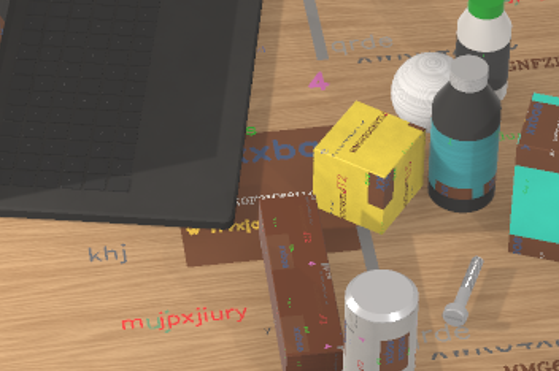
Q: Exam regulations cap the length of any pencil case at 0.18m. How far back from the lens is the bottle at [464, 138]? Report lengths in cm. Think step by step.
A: Physical size ≈ 5.4 cm
Edge pixels: (430, 131), (498, 136)
Apparent size = sqrt((498 - 430)^2 + (136 - 131)^2) = 68 px
Focal length ≈ 2950 px
Depth = focal length * physical size / apparent size = 2950 * 5.4 / 68 = 234.3 cm
